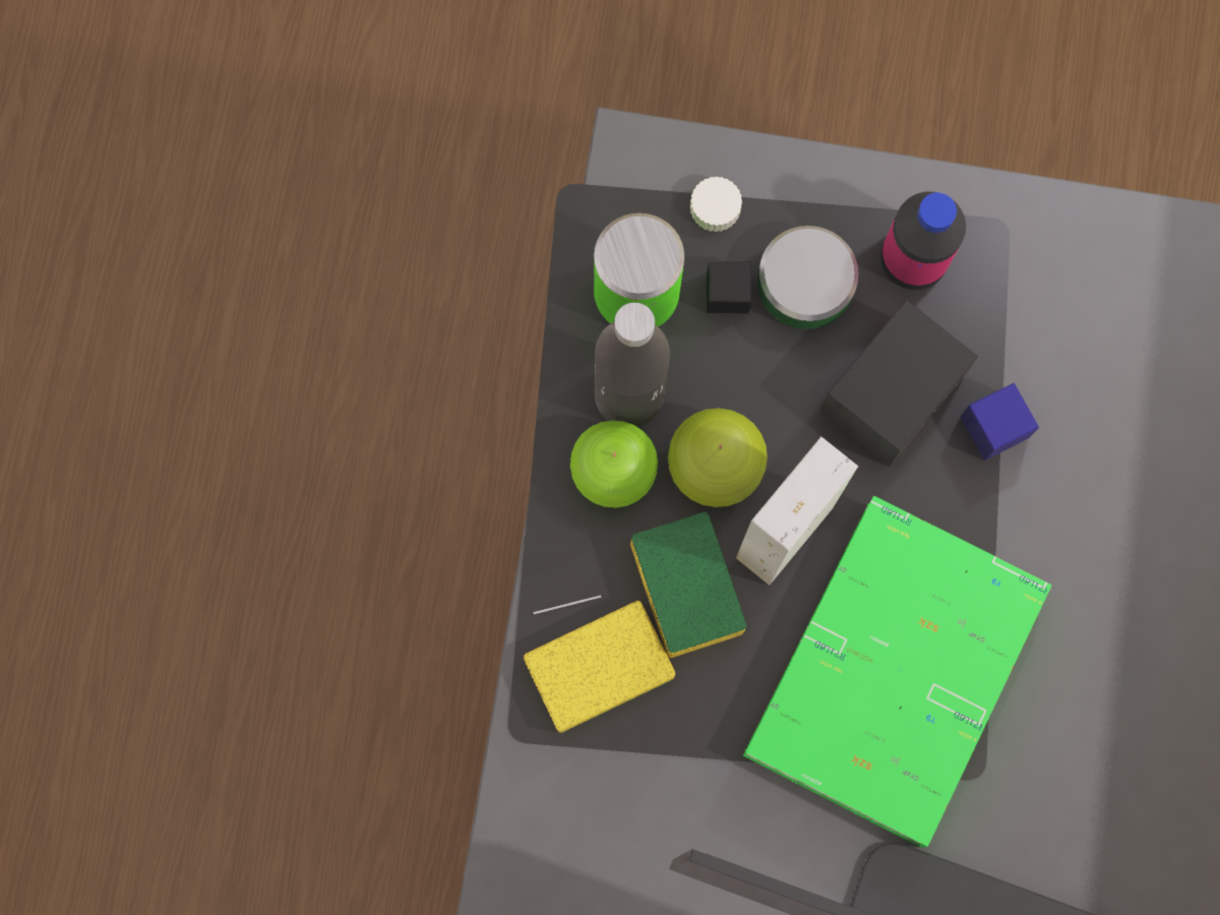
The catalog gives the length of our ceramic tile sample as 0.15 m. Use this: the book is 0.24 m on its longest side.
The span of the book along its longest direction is 0.24 m.
